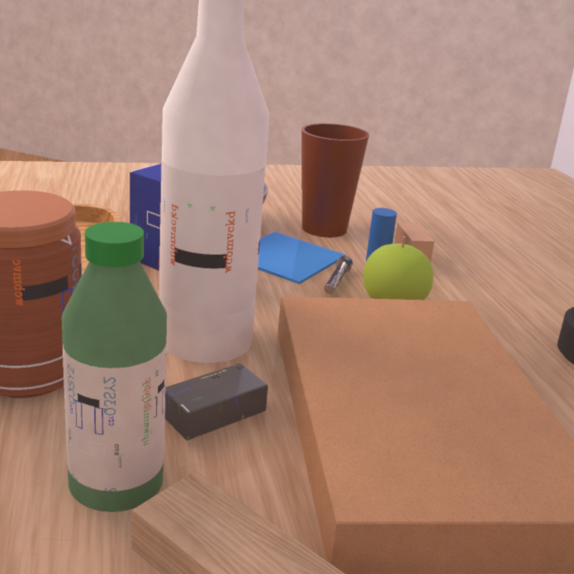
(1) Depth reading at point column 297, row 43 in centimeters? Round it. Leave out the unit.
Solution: 328
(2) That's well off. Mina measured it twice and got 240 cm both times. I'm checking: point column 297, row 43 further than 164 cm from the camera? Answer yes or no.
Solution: Yes
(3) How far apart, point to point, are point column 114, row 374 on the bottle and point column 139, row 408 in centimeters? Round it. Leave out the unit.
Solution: 2
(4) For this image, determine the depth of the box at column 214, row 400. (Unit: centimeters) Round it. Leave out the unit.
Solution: 36
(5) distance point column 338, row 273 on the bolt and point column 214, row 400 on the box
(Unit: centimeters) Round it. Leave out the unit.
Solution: 19
